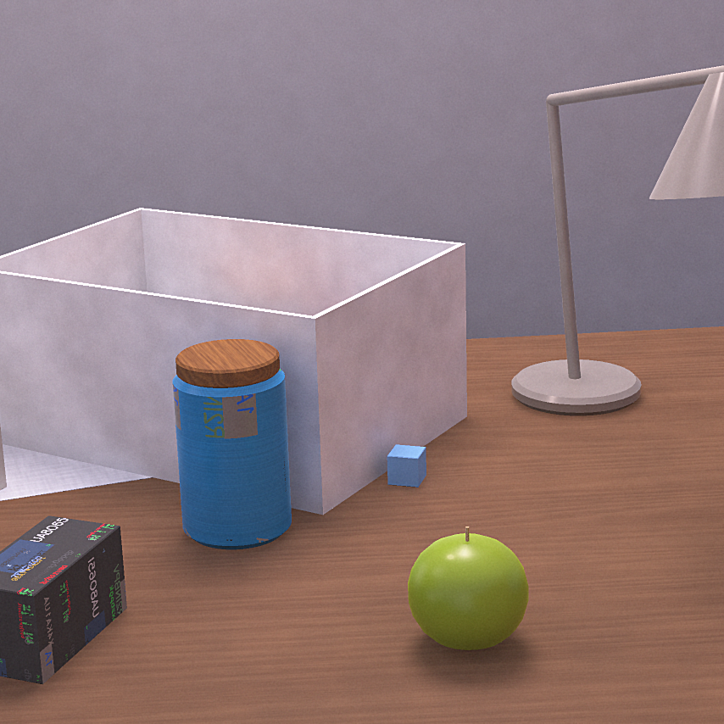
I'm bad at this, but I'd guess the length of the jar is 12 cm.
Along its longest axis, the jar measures 16.6 cm.
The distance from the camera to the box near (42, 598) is 109.1 cm.
